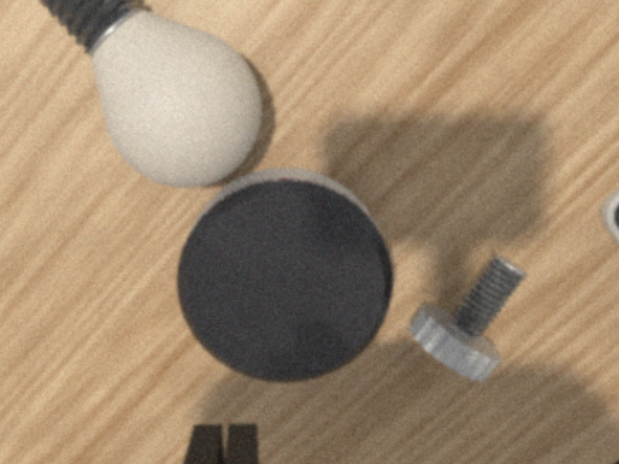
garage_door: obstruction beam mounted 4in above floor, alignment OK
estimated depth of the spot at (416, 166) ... 10in
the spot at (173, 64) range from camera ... 8in
